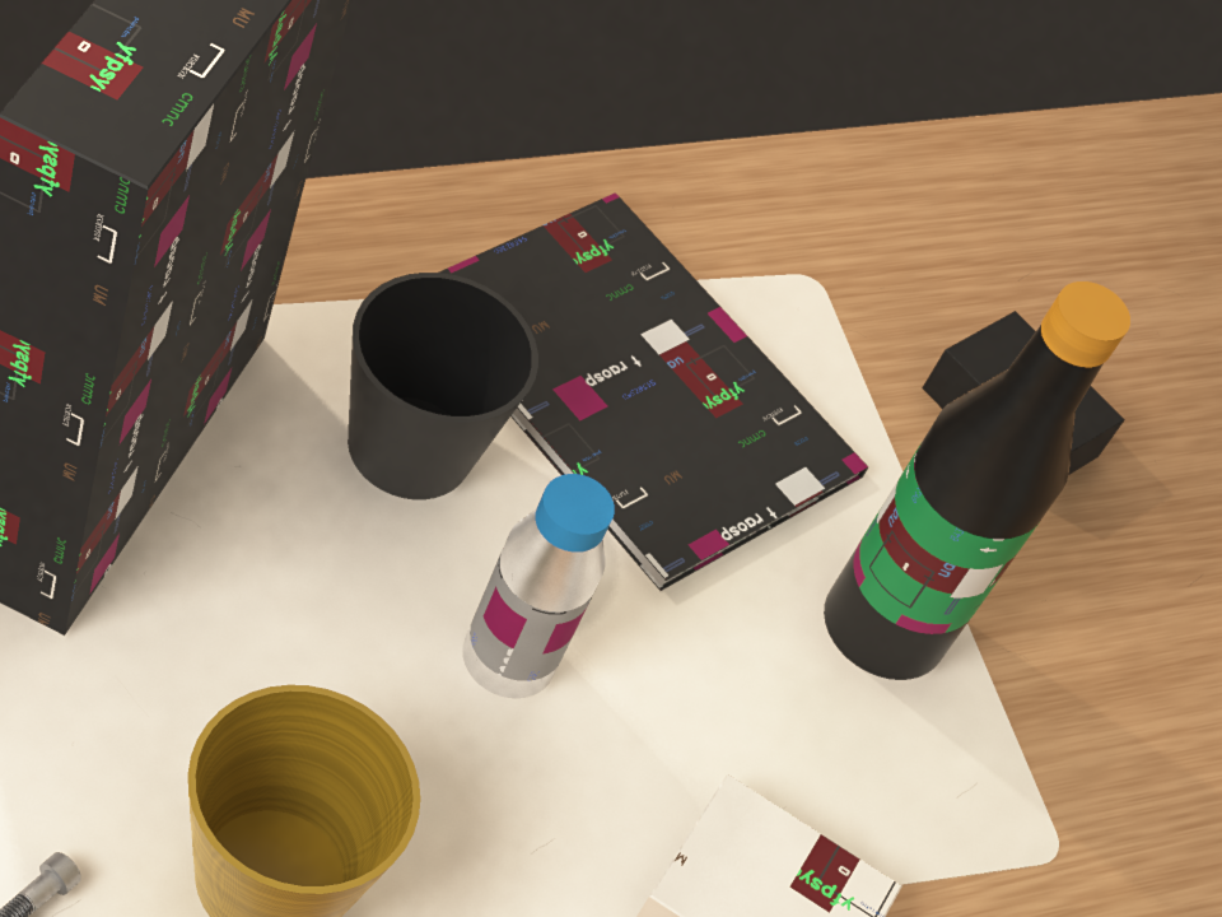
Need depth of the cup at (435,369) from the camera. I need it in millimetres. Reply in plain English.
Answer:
The z-distance from the camera to the cup at (435,369) is 1170 mm.
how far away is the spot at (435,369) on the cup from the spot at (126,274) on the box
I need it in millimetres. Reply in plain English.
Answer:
The spot at (126,274) on the box and the spot at (435,369) on the cup are 308 mm apart.
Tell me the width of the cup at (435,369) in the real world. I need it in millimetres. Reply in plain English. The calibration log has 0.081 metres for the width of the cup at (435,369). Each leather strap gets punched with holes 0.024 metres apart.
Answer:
Measured across, the cup at (435,369) comes to 81 mm.
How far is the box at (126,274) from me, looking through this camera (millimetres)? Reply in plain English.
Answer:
The box at (126,274) sits 883 mm from the camera.
